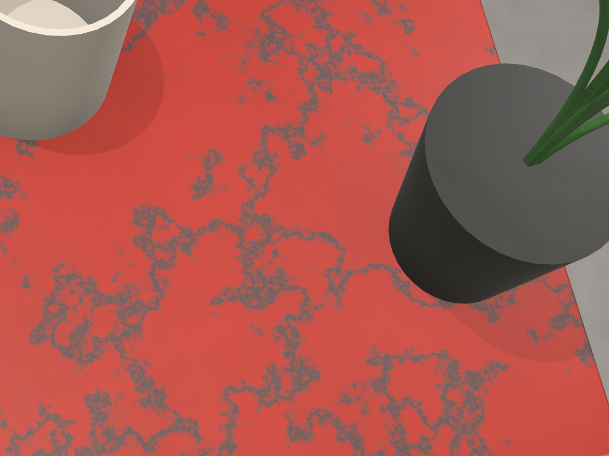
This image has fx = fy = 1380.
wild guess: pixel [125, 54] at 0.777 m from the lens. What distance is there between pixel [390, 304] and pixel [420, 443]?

0.066 m

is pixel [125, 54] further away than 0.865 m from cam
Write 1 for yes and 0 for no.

0

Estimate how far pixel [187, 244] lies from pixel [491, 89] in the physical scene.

0.15 m

